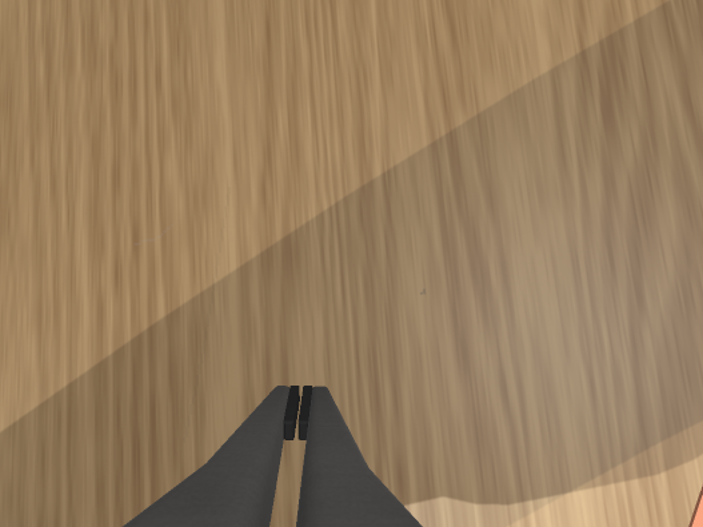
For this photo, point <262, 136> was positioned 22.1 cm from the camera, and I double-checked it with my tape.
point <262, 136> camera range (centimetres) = 22.1
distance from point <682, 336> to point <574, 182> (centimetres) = 6.5
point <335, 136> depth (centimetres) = 21.7
